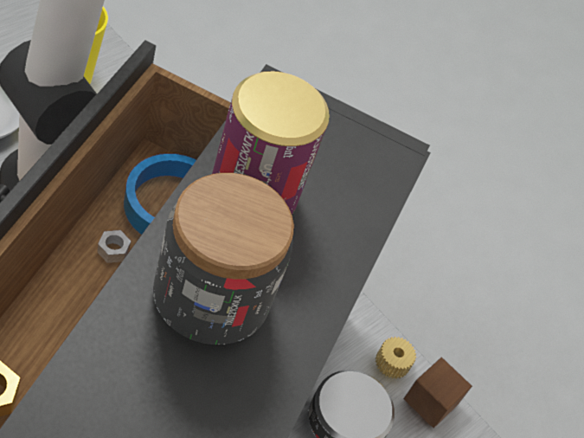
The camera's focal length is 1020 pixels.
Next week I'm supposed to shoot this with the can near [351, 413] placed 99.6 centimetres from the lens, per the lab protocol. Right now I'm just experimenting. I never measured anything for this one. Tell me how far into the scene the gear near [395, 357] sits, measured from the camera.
109.9 centimetres
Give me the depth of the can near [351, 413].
103.2 centimetres
